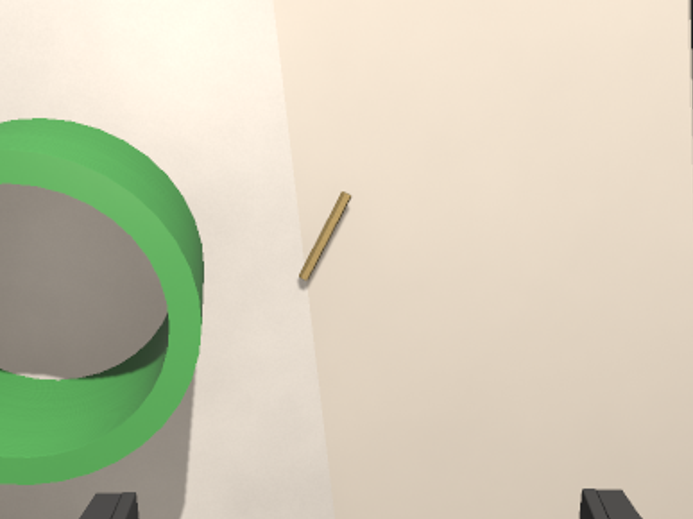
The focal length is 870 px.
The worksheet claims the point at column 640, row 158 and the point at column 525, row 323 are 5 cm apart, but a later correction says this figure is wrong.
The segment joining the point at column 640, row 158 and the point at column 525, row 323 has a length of 7 cm.
